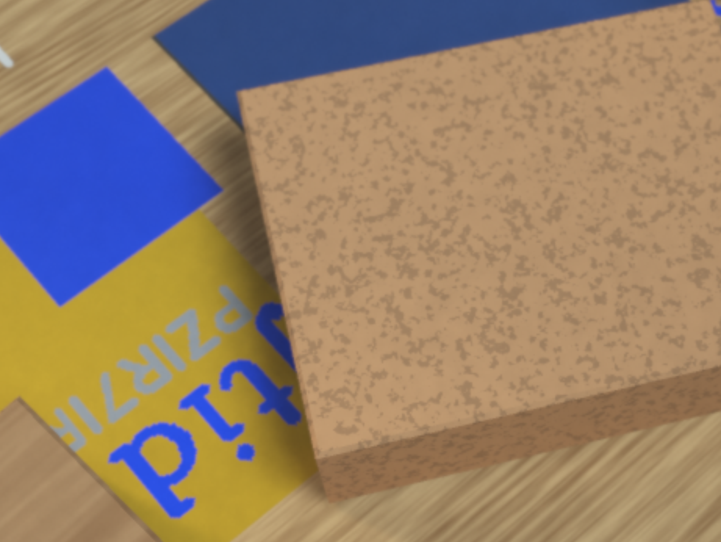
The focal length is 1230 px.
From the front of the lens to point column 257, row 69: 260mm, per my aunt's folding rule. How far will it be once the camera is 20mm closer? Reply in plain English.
It works out to 240mm.
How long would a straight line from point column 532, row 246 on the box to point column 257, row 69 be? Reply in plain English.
81mm
